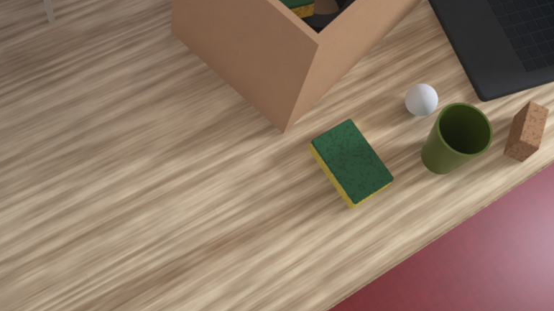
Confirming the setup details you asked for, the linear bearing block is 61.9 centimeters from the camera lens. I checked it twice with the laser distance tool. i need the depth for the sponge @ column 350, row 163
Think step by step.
True span: about 9.5 cm
Opposite edges: (328, 131), (373, 195)
Span in the image = sqrt((373 - 328)^2 + (195 - 131)^2) = 78 px
Focal length: about 720 px
Depth = focal length * true span / span in the image = 720 * 9.5 / 78 = 87.7 cm
